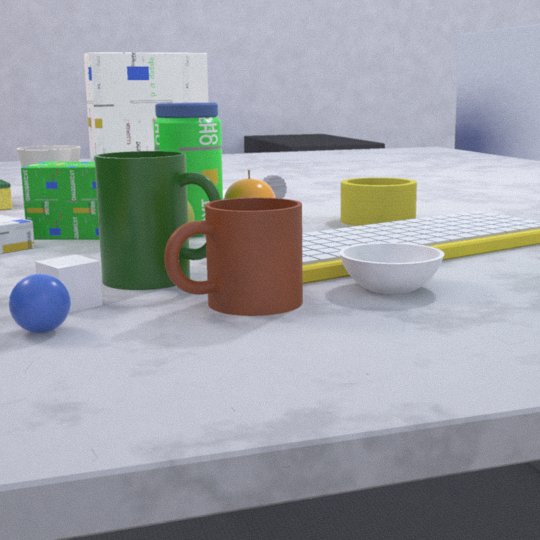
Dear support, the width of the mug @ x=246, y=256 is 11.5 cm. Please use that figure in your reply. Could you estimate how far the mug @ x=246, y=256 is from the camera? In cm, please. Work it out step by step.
Actual size ≈ 11.5 cm (your figure)
Edges: (164, 256), (302, 256)
Size in pixels = 302 - 164 = 138 px
Focal length ≈ 800 px
Depth = focal length · actual size / size in pixels = 800 · 11.5 / 138 = 66.7 cm
